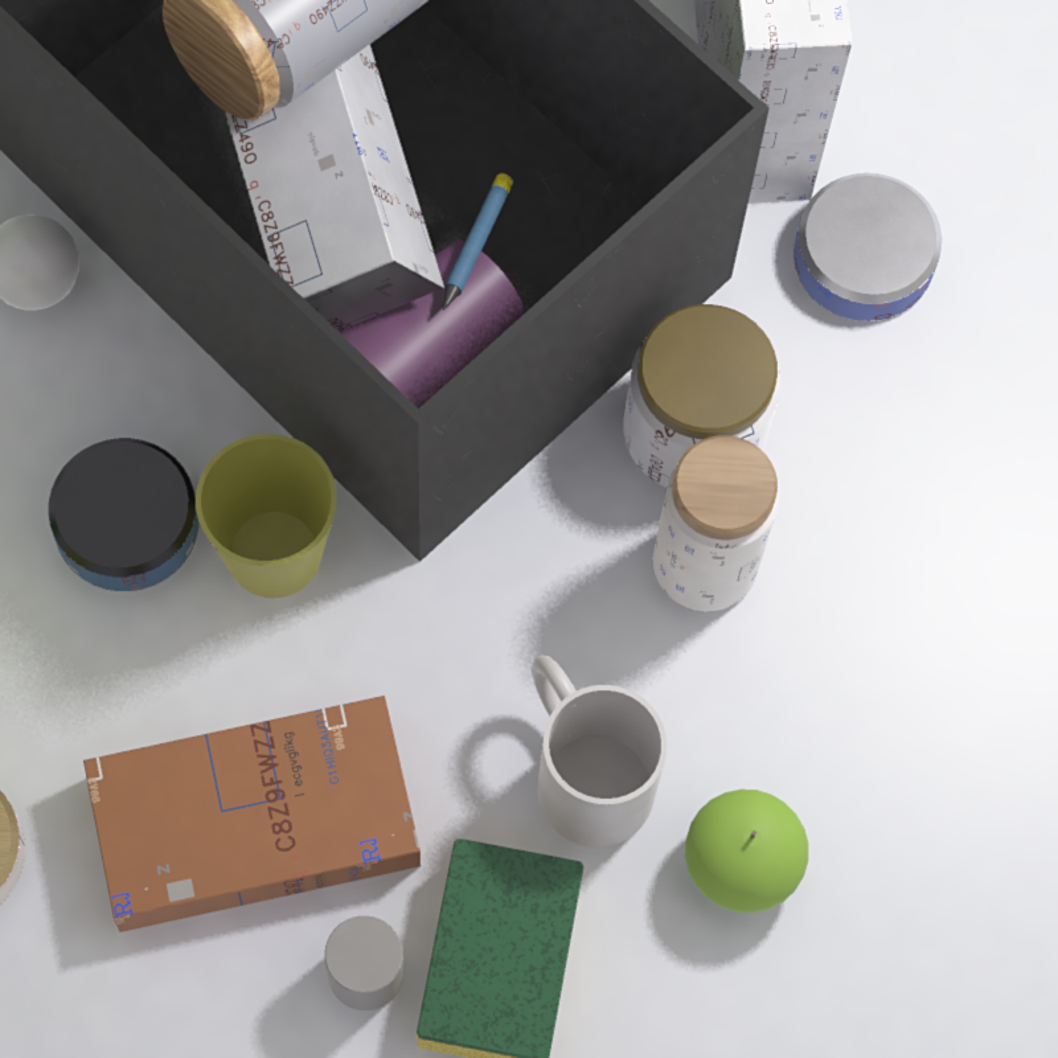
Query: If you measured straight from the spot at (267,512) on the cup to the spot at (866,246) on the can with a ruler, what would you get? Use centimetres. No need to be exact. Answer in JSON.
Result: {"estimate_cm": 39}
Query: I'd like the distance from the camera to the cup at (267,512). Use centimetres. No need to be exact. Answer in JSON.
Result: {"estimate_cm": 180}
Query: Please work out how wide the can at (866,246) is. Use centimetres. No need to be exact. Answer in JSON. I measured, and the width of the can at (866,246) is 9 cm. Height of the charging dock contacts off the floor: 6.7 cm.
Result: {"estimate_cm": 9}
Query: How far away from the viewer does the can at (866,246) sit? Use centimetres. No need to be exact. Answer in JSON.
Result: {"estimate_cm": 195}
